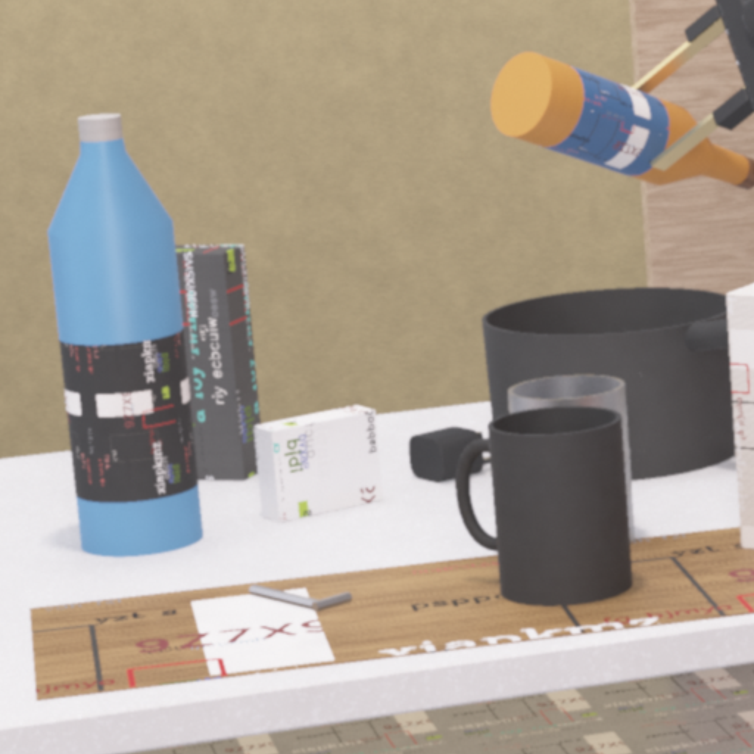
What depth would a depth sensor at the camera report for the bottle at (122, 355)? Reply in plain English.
The camera is separated from the bottle at (122, 355) by 2.24 metres.
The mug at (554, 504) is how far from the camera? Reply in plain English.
The camera is separated from the mug at (554, 504) by 2.06 metres.
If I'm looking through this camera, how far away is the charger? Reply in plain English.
The distance between the lens and the charger is 2.43 metres.
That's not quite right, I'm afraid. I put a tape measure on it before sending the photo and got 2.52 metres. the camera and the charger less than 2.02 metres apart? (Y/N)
N
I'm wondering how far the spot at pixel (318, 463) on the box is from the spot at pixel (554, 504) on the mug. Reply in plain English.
As the crow flies, the spot at pixel (554, 504) on the mug to the spot at pixel (318, 463) on the box is 0.37 metres.
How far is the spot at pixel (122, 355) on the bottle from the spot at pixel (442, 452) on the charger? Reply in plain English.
Measured in 3D, the distance from the spot at pixel (122, 355) on the bottle to the spot at pixel (442, 452) on the charger is 0.3 metres.
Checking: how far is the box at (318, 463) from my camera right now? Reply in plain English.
In camera coordinates, the box at (318, 463) has a depth of 2.44 metres.
